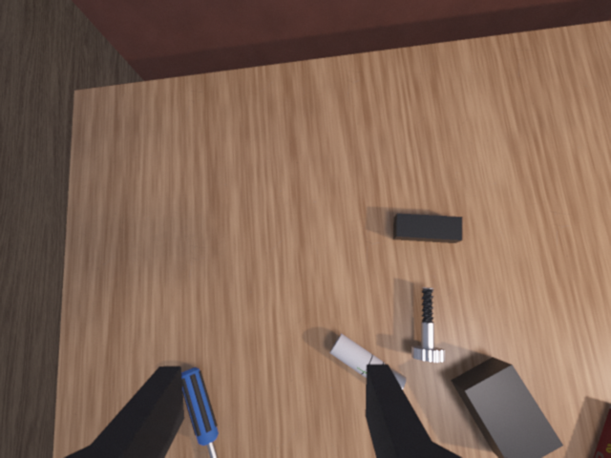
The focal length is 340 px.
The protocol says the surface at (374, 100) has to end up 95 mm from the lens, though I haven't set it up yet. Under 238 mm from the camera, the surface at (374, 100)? no
